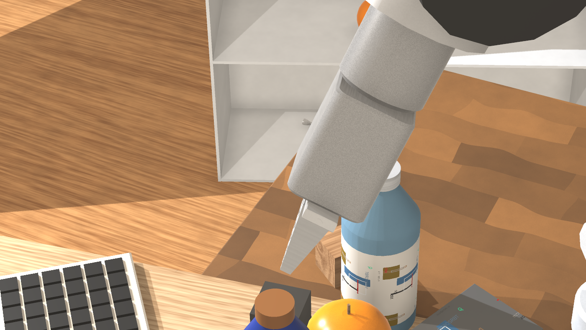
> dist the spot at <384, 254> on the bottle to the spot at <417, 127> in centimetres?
~32cm
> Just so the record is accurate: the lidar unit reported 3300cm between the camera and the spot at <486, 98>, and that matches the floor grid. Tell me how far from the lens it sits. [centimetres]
Roughly 146cm. The 3300cm figure must have the wrong number or unit.
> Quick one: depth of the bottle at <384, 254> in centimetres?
Roughly 112cm from the viewpoint.
